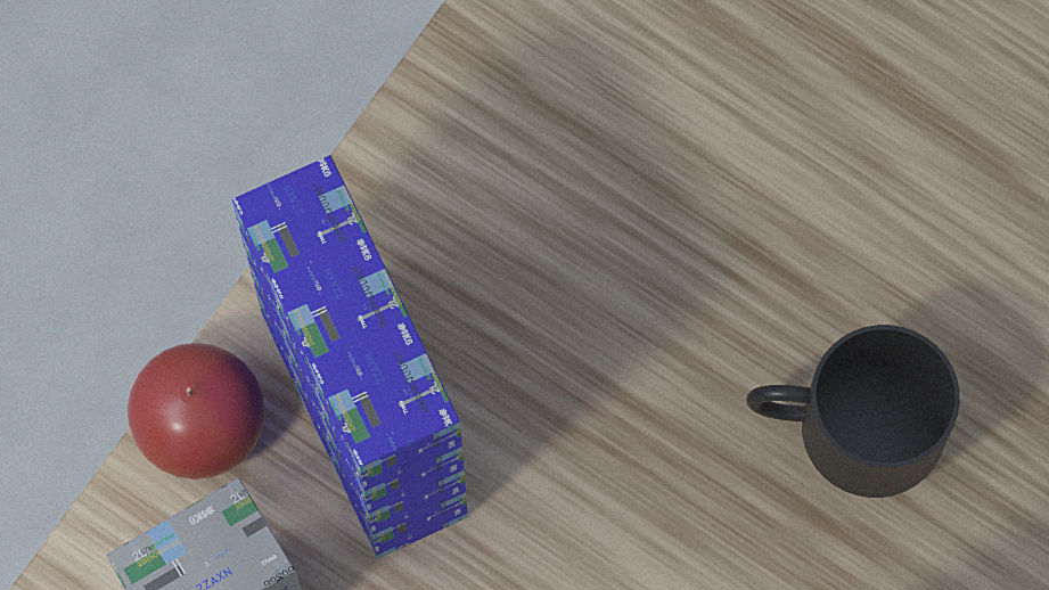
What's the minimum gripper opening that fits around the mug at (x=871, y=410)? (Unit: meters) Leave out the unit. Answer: 0.1
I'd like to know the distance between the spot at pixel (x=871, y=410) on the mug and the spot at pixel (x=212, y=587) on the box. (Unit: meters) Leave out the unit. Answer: 0.4
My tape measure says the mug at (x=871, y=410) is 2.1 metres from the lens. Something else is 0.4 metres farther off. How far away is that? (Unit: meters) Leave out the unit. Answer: 2.5
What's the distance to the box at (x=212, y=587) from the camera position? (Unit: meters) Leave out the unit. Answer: 1.9
